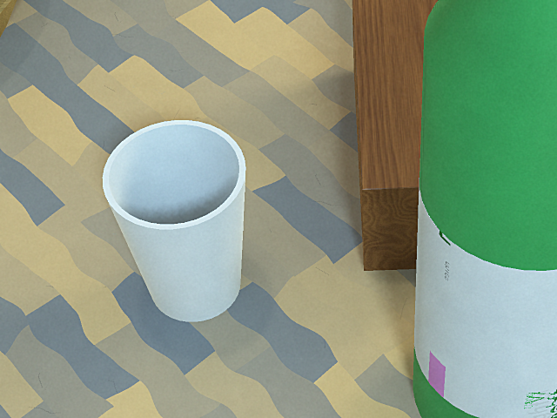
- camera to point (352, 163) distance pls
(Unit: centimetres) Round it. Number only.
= 73
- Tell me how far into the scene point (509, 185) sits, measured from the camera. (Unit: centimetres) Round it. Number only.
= 45
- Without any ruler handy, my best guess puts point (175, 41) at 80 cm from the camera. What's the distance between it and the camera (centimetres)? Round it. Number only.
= 81
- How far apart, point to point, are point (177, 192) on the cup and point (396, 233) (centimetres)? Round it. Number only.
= 11
